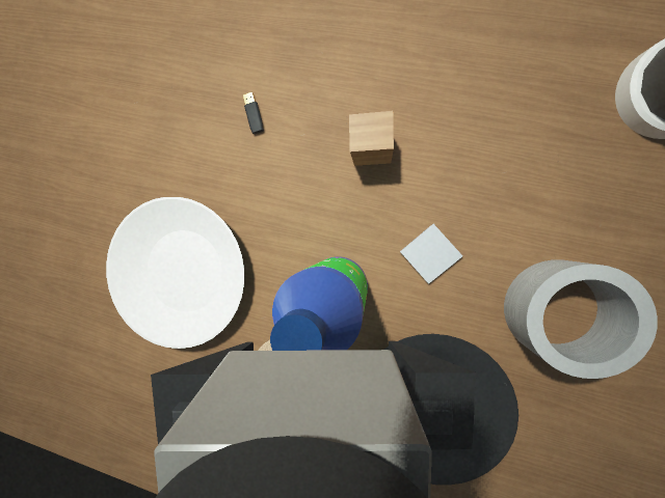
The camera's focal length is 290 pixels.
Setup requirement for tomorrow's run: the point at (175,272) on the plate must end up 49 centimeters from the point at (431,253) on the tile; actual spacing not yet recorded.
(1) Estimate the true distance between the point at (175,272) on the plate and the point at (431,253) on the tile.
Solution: Around 31.4 centimeters
